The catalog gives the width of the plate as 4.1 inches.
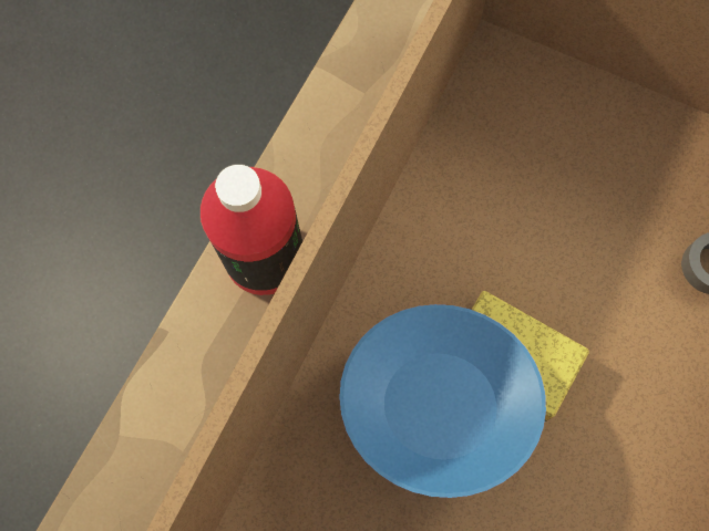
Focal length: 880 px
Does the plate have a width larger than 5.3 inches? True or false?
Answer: false
